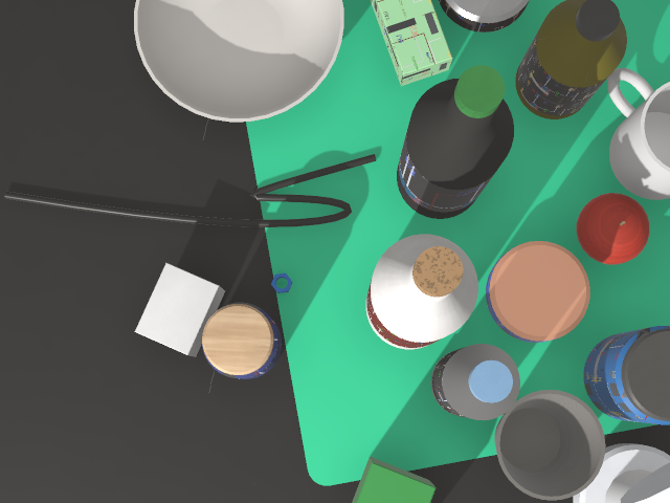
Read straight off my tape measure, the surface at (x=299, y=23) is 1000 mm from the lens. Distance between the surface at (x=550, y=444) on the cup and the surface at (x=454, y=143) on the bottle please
314 mm.
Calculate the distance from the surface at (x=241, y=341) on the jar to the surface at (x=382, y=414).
155 mm.
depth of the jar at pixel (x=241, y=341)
882 mm.
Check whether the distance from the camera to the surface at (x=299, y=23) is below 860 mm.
No.
